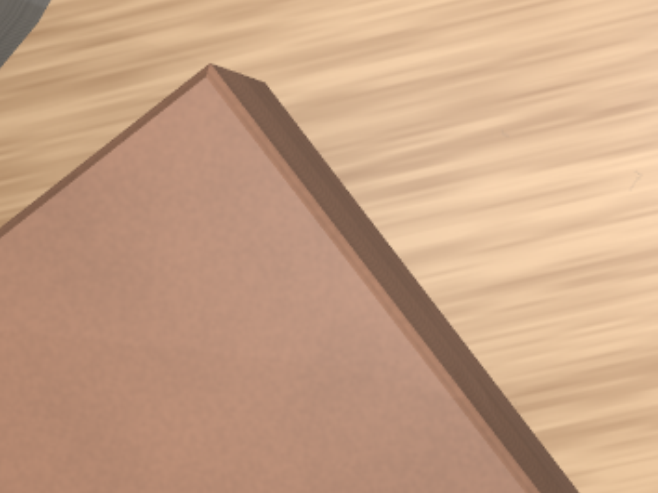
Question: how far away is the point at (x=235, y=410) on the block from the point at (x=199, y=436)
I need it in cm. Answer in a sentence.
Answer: It's about 0.5 centimeters.

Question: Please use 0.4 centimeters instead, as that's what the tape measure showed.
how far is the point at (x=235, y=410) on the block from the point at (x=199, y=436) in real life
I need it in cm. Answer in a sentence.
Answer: I'll go with the given 0.4 centimeters.

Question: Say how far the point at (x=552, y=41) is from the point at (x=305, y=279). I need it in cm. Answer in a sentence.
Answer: I get 4.7 centimeters.

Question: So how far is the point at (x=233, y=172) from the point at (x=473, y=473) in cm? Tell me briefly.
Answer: Straight line: 3.4 centimeters.

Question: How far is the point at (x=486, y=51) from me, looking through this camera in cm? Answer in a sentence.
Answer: It's 11.1 centimeters away.

